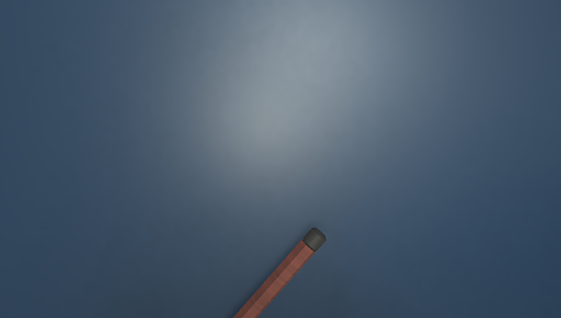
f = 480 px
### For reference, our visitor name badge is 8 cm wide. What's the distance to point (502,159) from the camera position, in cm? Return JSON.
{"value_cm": 23.9}

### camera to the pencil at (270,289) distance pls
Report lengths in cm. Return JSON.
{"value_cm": 23.7}

